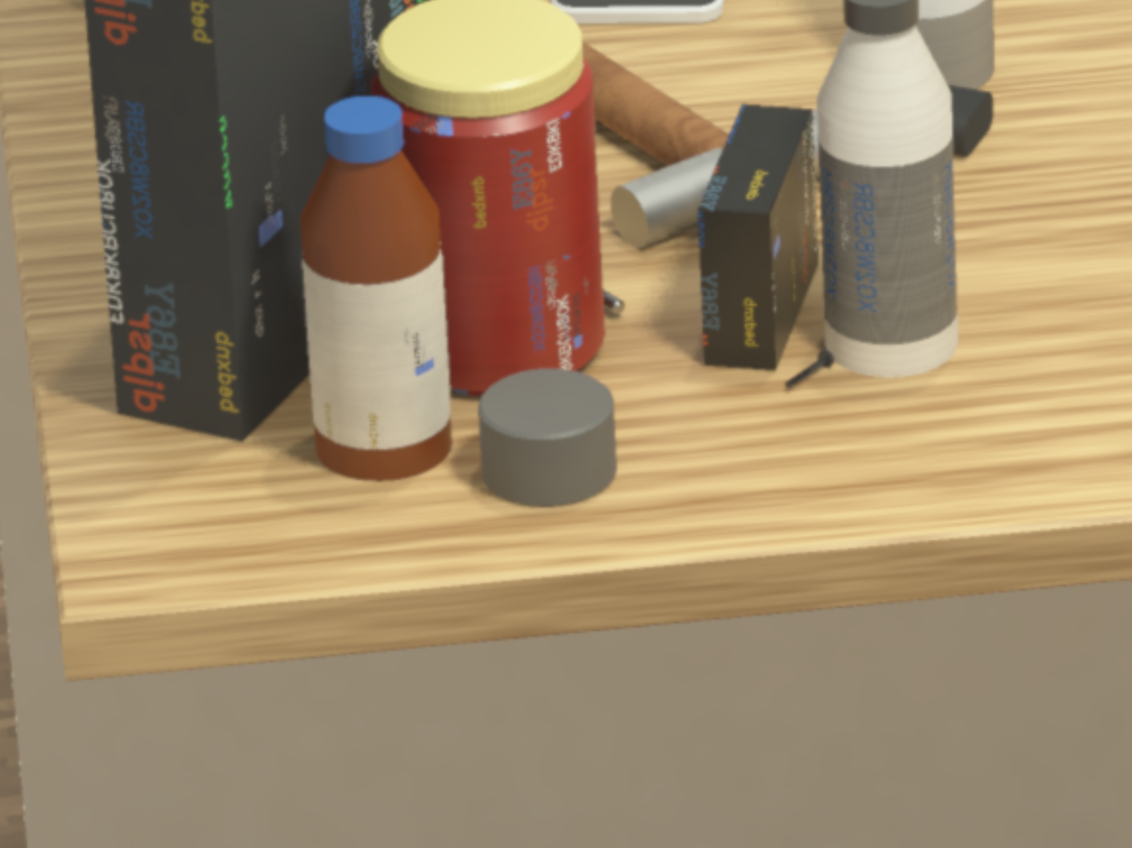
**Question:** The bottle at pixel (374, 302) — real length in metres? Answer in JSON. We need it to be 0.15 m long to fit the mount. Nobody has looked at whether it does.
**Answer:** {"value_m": 0.16}

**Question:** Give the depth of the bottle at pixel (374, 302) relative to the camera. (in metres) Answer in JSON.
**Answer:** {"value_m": 3.61}

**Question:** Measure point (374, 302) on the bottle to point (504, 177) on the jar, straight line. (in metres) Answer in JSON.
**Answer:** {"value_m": 0.08}

